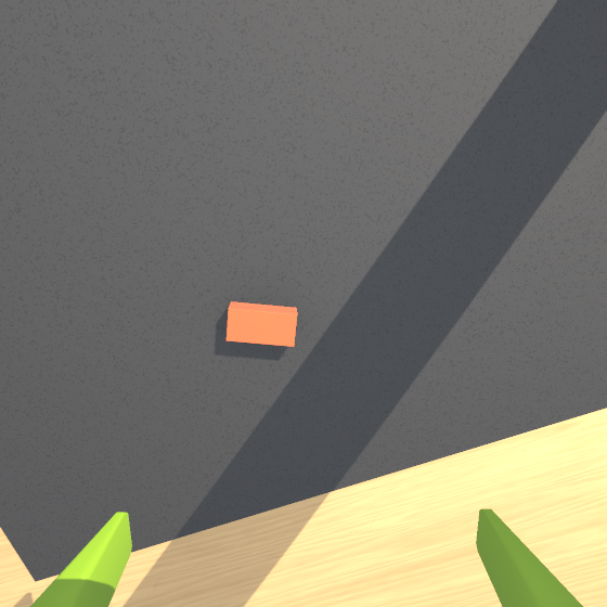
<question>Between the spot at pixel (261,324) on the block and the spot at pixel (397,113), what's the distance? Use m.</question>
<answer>0.16m</answer>
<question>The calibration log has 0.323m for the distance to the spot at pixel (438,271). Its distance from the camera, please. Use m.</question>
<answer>0.323m</answer>
